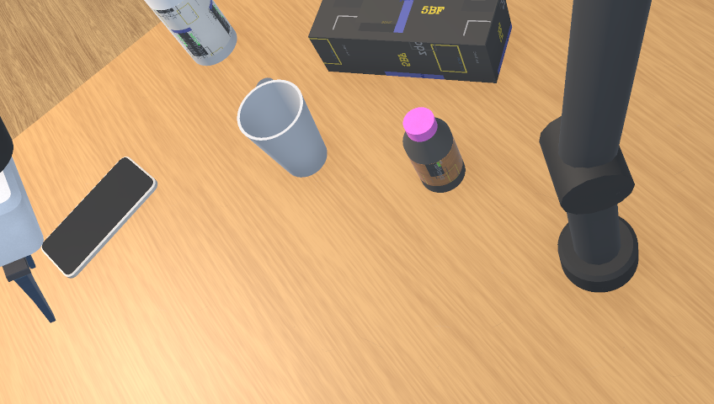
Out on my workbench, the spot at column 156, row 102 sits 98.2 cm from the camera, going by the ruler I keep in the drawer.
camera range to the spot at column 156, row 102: 98.2 cm
